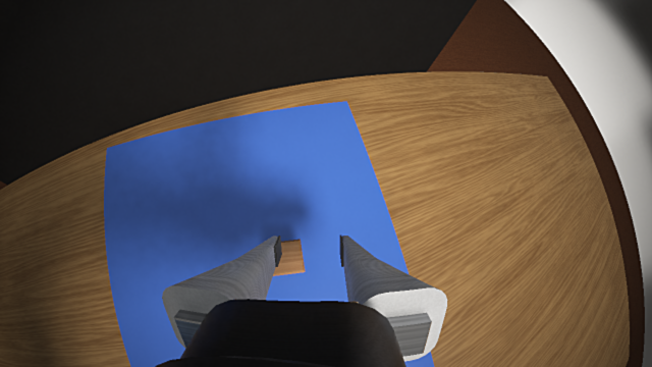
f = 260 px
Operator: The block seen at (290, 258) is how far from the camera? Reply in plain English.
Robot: The distance from the camera to the block seen at (290, 258) is 17.7 centimetres.
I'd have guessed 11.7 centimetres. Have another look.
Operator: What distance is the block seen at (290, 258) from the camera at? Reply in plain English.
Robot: The block seen at (290, 258) has a depth from the camera of 17.7 centimetres.
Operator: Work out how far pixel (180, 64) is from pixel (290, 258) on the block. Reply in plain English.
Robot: Pixel (290, 258) on the block and pixel (180, 64) are 58 centimetres apart.
